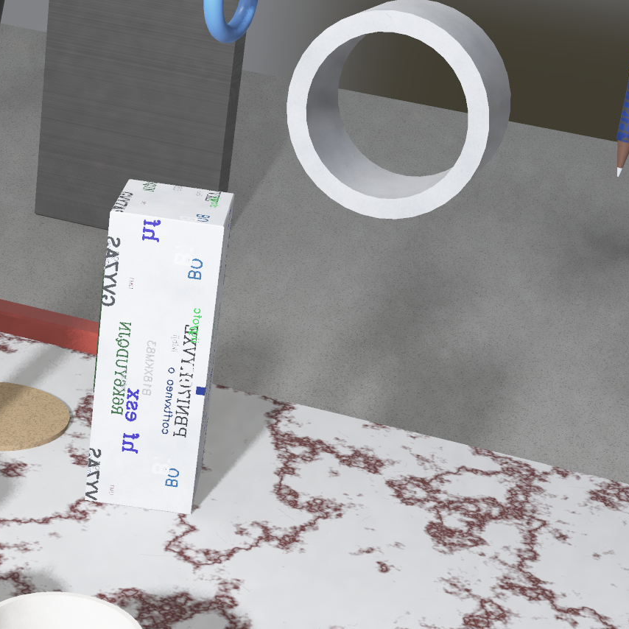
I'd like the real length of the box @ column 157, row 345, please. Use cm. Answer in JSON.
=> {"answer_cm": 20.8}
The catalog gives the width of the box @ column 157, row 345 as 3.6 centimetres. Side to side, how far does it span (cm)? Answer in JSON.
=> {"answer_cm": 3.6}
